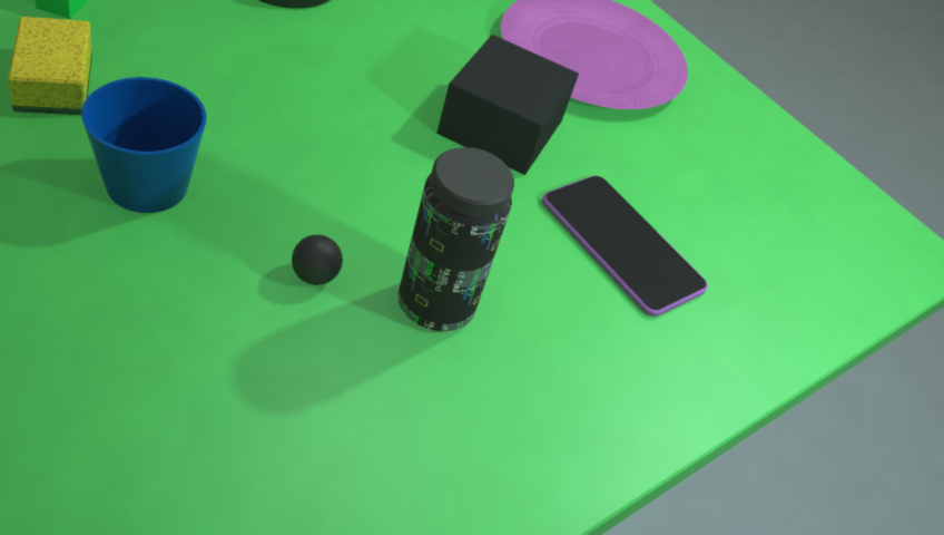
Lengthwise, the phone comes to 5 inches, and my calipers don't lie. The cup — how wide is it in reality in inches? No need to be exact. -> 3
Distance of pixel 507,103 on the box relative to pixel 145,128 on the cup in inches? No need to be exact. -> 10
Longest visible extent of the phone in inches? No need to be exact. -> 5
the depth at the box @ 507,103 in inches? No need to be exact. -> 29
